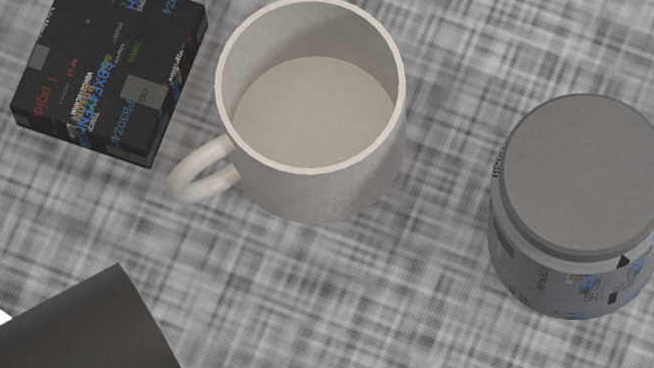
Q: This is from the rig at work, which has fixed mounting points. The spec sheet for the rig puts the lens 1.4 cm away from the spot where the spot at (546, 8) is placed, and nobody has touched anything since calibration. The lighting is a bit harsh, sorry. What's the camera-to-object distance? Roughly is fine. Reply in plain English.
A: Roughly 1.4 m. The 1.4 cm figure must have the wrong number or unit.
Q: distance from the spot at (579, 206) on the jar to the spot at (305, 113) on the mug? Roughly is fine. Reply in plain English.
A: About 0.2 m apart.
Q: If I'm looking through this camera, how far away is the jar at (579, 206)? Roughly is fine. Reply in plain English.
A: The camera is 1.3 m from the jar at (579, 206).
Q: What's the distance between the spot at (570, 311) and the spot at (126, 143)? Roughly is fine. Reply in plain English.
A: It comes to 0.2 m.
